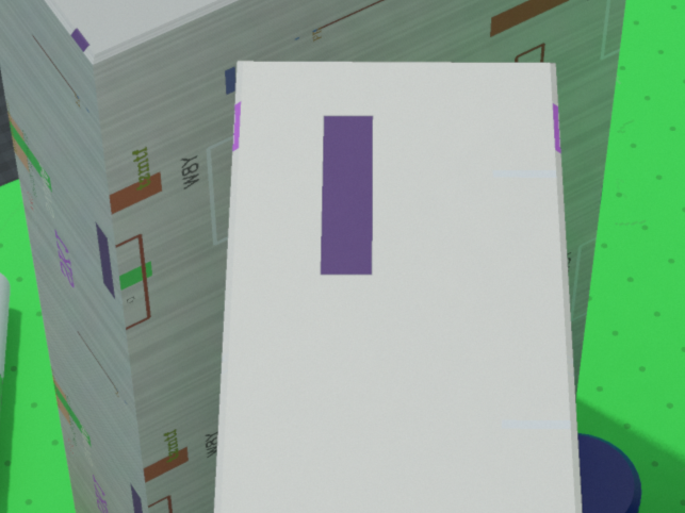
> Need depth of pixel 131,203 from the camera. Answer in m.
0.35 m.
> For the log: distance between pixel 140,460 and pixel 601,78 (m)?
0.098 m.
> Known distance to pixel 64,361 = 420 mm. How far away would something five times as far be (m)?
2.1 m.
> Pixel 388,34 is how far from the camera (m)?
0.355 m.
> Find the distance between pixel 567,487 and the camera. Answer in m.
0.271 m.
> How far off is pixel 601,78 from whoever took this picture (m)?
0.395 m.
